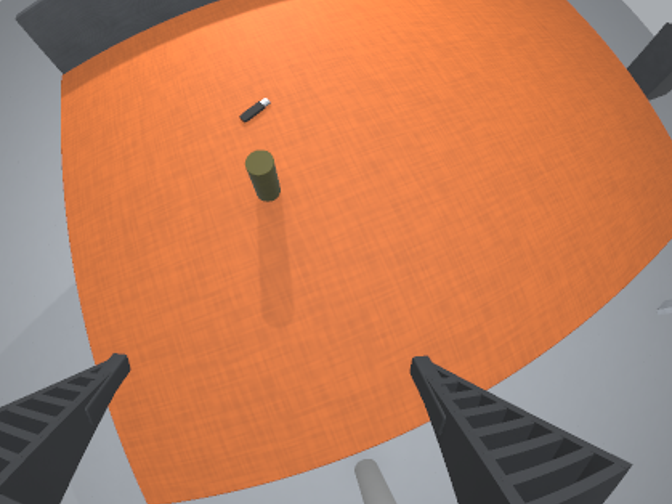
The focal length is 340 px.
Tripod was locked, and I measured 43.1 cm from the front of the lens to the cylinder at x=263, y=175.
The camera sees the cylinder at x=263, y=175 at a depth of 43.1 cm.
